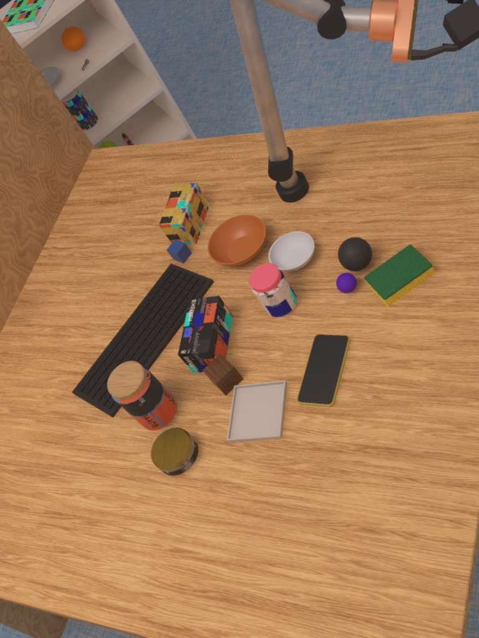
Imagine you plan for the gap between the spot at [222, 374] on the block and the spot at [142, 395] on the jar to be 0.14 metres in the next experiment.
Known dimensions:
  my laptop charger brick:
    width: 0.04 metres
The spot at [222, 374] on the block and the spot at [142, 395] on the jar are 0.16 metres apart.
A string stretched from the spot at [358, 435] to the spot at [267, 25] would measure 2.44 metres.
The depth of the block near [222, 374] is 1.48 metres.
